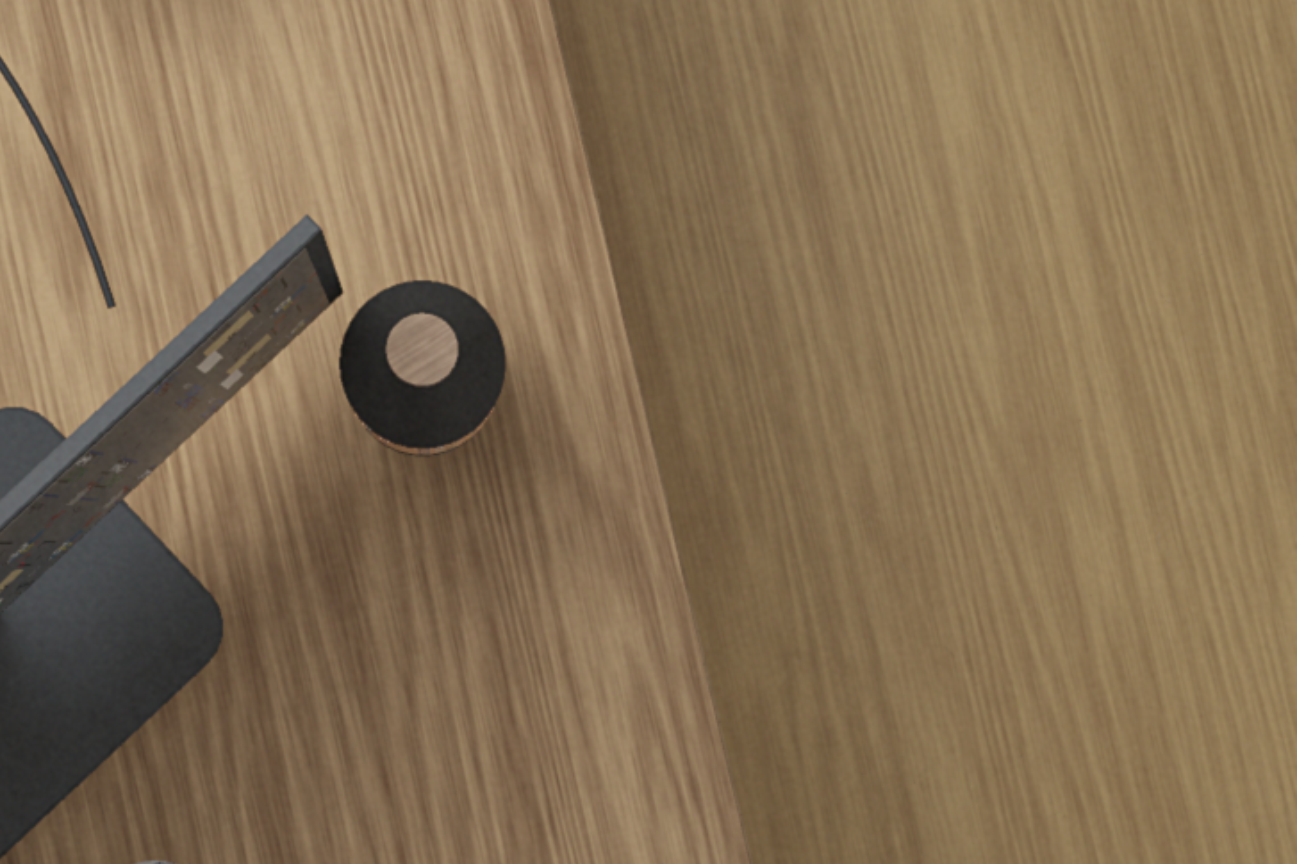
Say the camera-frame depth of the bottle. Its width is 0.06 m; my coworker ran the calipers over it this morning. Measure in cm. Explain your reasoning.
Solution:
Physical span ≈ 6.0 cm (given)
Edges: (363, 306), (482, 426)
Span in pixels = √((482 - 363)² + (426 - 306)²) = 169 px
Focal length ≈ 3250 px
Distance = focal length · physical span / span in pixels = 3250 · 6.0 / 169 = 115.4 cm
